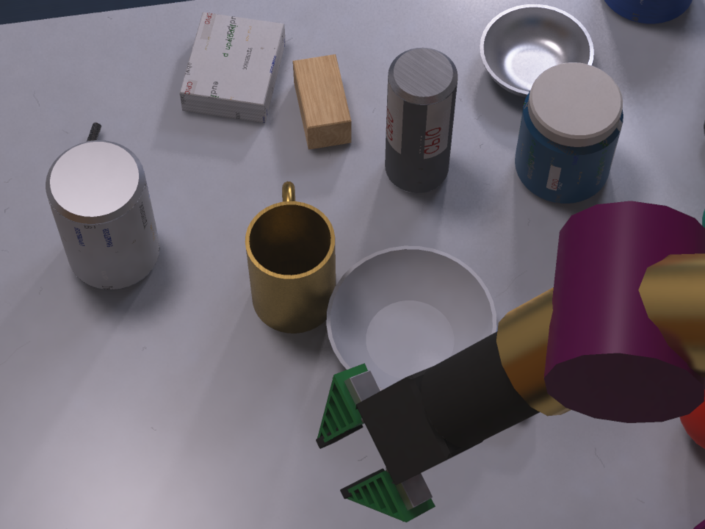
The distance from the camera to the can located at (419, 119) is 1166 millimeters.
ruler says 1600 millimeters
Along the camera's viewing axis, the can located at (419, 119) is 1600 millimeters out.
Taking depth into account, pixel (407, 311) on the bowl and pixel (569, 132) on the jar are 258 millimeters apart.
